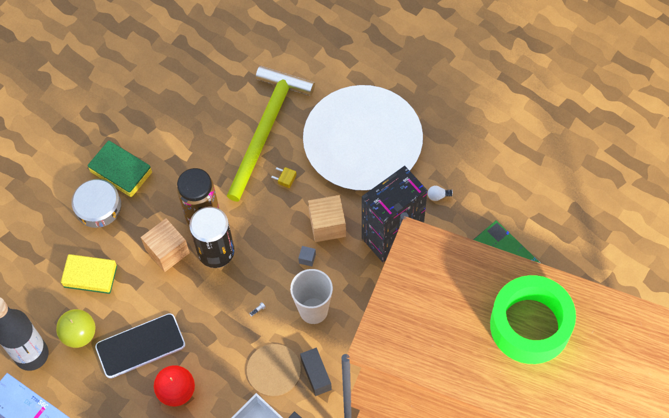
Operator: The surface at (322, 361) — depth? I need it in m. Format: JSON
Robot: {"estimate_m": 2.1}
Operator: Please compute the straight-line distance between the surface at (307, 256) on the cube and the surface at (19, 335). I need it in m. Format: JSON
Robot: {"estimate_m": 0.5}
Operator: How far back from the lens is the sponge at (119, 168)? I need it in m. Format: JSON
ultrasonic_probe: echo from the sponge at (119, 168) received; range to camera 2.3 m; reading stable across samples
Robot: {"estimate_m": 2.3}
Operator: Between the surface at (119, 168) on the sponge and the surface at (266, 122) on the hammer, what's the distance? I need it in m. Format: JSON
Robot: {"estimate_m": 0.3}
